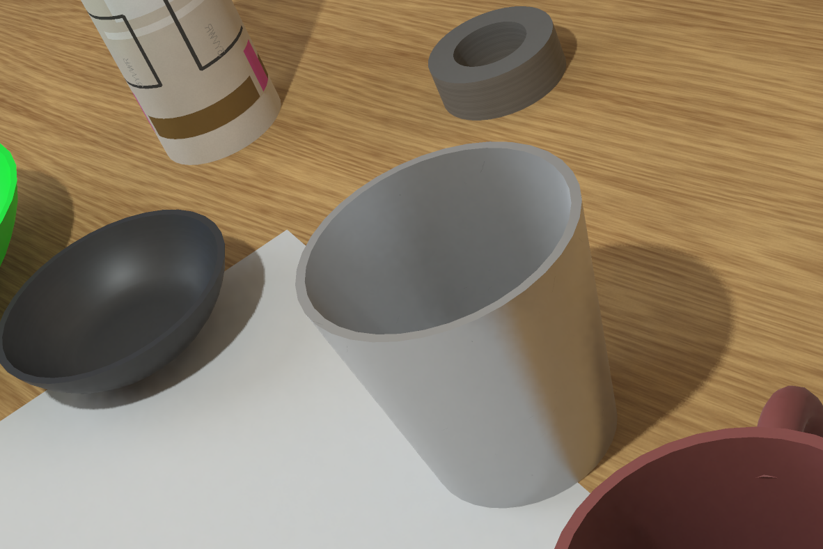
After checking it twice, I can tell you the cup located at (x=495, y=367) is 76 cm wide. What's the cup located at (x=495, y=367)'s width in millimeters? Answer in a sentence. That 76 cm doesn't fit this picture. I'd estimate 76 mm.
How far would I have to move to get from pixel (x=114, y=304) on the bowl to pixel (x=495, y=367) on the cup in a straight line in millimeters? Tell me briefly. ~248 mm
